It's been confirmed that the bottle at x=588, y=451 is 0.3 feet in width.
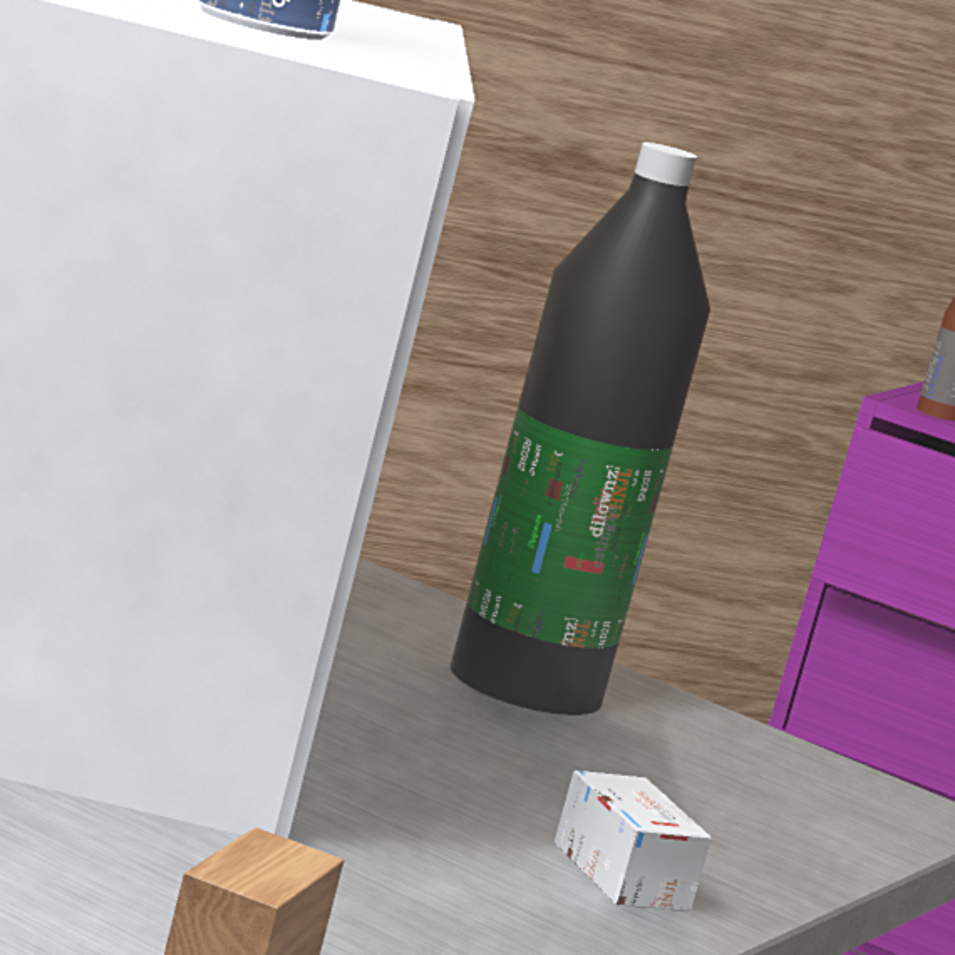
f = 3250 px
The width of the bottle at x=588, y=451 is 0.3 feet.
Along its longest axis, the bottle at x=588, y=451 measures 1.1 feet.
